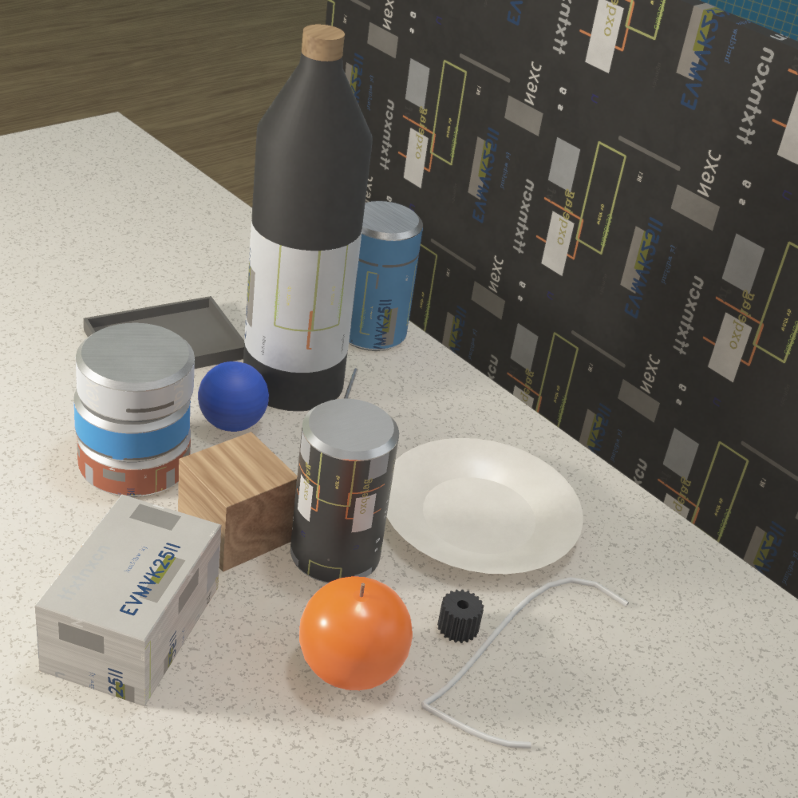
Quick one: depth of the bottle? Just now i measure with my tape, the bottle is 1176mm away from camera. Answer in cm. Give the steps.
Depth: about 117.6 cm (from the question)
There's nothing to calculate: the depth is 117.6 cm.
